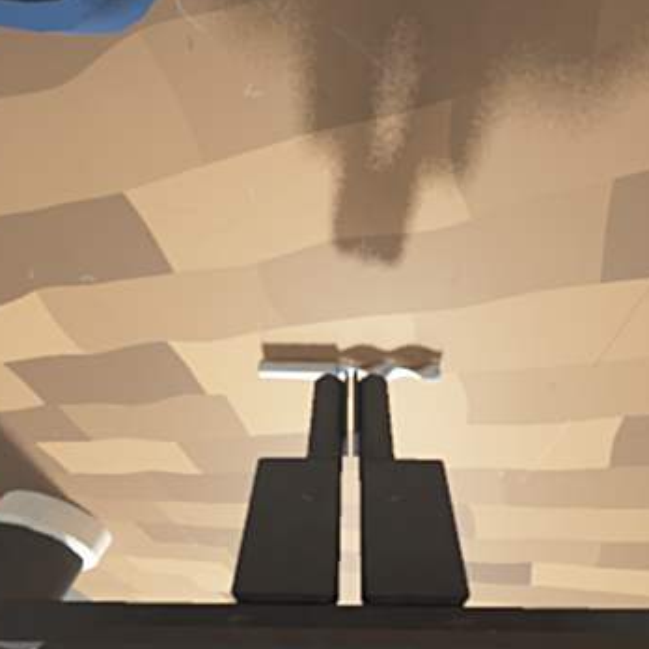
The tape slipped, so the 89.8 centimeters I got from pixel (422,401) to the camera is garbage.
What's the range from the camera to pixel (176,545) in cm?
31.3 cm
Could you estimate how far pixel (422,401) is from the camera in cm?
15.3 cm
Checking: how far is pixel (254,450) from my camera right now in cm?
20.3 cm
